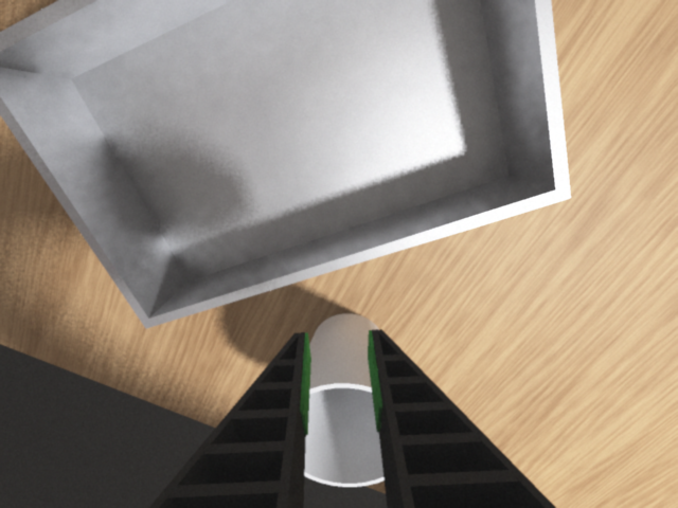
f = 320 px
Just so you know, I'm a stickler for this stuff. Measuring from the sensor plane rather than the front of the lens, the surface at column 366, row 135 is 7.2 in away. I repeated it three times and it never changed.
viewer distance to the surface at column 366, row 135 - 7.2 in
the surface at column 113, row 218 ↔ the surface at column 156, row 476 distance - 64 in
